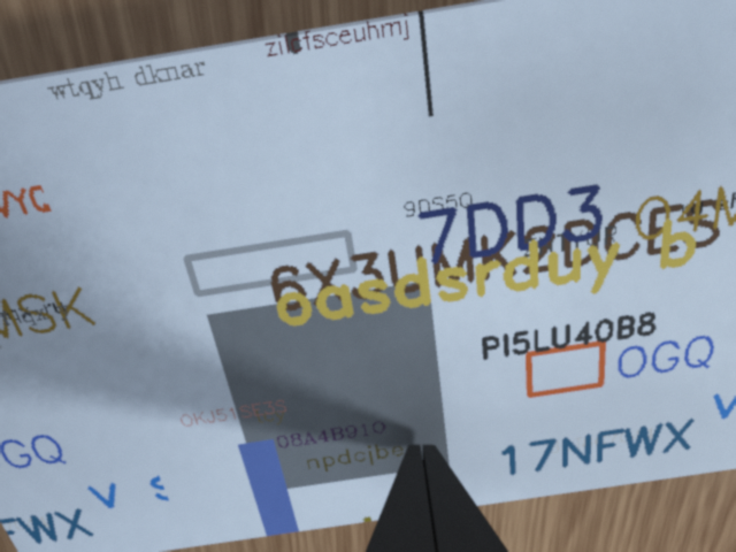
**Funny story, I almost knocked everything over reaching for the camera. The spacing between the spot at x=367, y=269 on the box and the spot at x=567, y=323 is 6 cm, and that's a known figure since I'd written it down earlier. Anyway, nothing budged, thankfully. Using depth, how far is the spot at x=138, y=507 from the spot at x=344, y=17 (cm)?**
16.4 centimetres.

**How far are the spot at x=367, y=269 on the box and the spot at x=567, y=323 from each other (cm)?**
6 centimetres.

